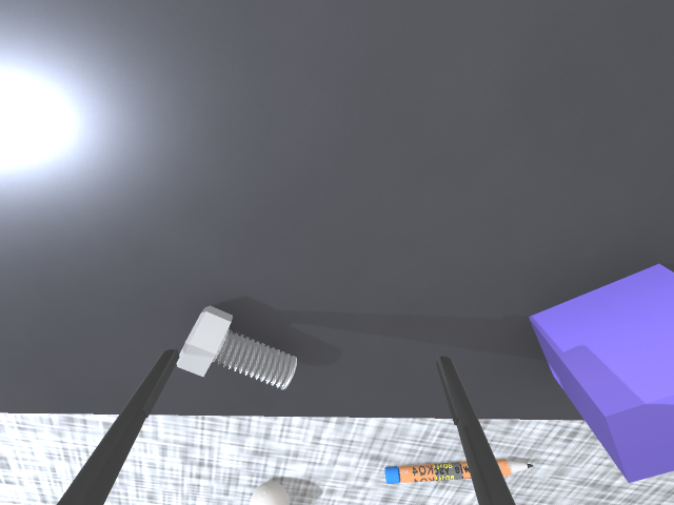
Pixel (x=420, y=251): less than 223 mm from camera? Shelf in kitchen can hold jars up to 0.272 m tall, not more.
Yes.

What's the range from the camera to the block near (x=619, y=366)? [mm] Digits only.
123

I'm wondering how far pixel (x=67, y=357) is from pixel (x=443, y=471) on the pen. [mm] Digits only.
214

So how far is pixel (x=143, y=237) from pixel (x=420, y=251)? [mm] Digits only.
114

